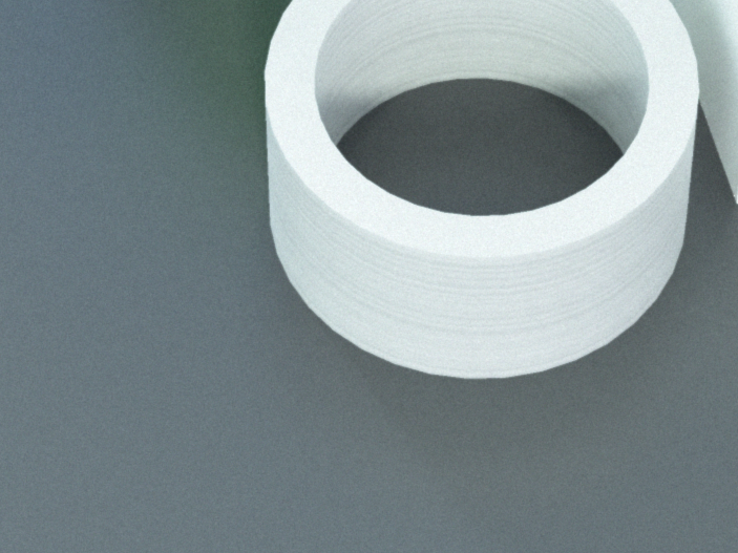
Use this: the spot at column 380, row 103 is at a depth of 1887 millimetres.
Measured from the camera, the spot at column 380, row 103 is 1887 millimetres away.
